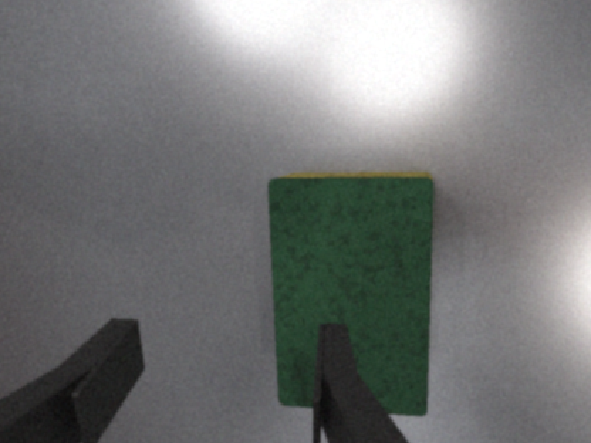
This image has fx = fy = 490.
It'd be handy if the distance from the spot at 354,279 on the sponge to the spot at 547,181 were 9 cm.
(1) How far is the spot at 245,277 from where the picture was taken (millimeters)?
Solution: 215 mm.
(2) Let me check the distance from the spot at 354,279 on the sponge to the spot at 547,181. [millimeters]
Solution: 81 mm.
